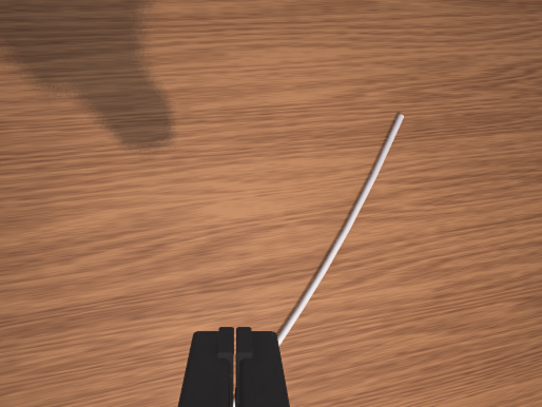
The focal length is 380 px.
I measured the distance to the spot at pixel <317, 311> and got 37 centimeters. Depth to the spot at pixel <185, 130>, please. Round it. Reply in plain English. In camera coordinates, the spot at pixel <185, 130> has a depth of 33 centimeters.
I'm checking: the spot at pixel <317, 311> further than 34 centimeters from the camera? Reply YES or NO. YES
